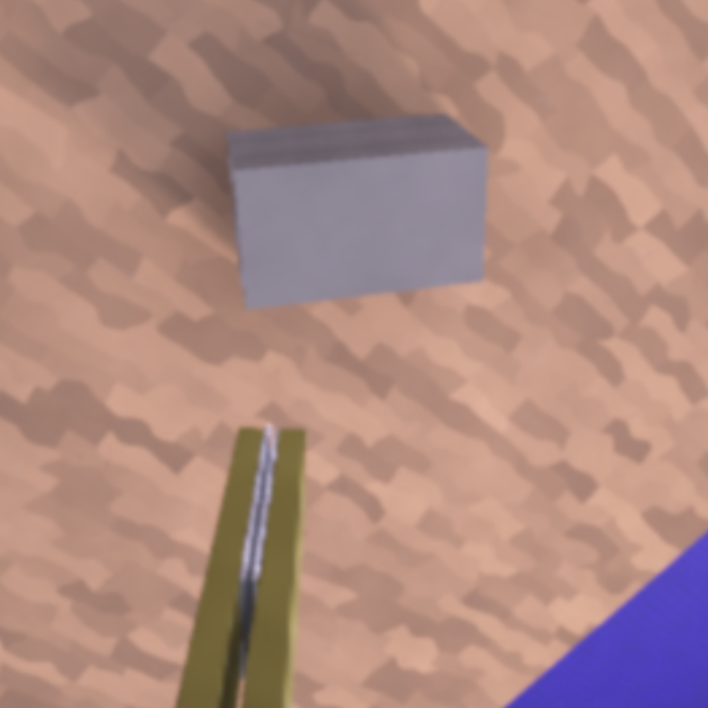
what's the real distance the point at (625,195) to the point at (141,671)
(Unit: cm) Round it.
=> I'd say 39 cm.
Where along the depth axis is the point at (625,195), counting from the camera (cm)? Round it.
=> 39 cm or so.
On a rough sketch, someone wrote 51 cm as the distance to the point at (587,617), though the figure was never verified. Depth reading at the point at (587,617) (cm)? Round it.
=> About 55 cm.
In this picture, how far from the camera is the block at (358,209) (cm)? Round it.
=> Approximately 31 cm.
